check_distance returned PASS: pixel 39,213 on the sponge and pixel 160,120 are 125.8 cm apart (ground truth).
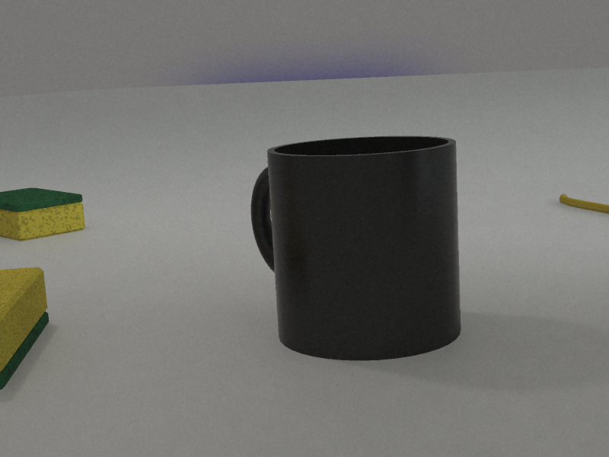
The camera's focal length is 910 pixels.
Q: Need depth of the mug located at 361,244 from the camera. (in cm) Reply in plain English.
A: 30.7 cm from the camera.
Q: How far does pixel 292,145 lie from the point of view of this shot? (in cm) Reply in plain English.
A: That's 35.4 cm.
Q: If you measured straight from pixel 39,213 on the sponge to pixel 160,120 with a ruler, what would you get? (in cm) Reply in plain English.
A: That's given as 125.8 cm.
